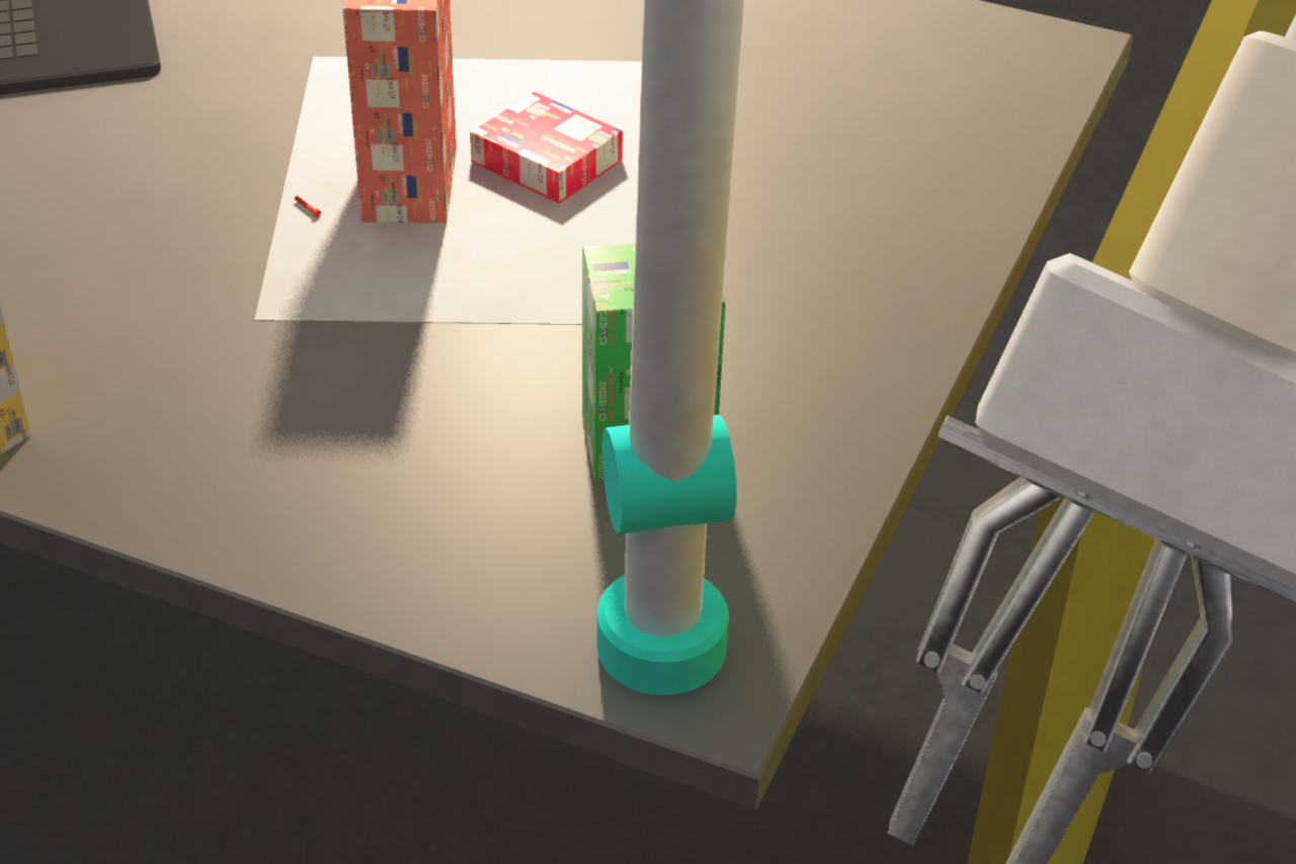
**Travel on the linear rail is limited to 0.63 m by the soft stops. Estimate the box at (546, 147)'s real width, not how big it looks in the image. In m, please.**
0.1

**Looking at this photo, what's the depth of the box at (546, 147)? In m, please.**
1.51

